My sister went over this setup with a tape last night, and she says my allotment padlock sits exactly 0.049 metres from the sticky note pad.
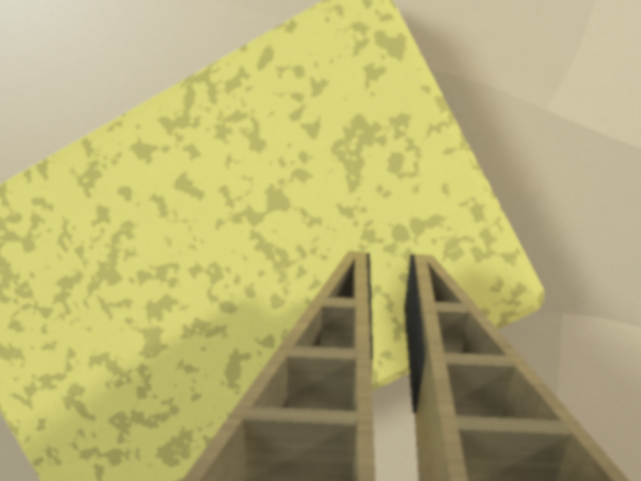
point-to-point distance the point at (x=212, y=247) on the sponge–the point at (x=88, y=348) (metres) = 0.033
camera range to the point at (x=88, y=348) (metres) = 0.145
